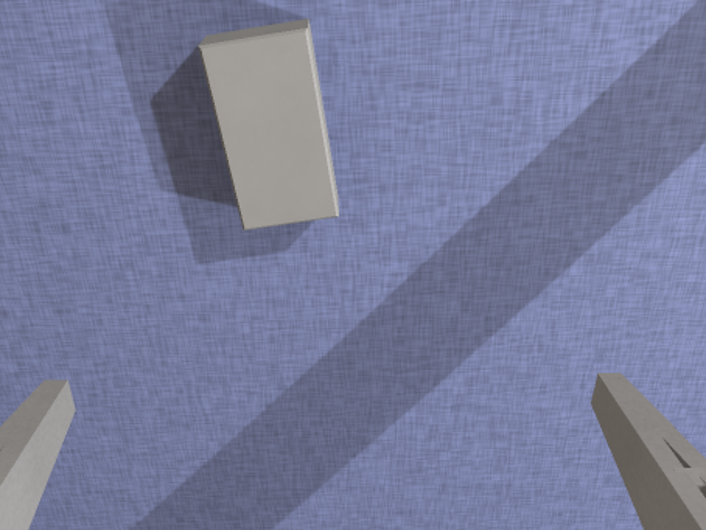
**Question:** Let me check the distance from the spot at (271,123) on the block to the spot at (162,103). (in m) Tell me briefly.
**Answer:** I'd say 0.072 m.

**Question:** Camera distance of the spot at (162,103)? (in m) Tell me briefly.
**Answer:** It's 0.401 m away.

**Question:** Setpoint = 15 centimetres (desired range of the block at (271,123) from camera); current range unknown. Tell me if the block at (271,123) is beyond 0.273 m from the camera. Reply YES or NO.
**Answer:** YES.

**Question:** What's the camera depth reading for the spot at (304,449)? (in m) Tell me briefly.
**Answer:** 0.529 m or so.

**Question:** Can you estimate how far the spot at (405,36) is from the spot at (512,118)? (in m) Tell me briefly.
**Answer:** About 0.08 m apart.

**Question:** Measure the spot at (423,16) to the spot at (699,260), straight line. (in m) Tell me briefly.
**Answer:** Straight line: 0.242 m.

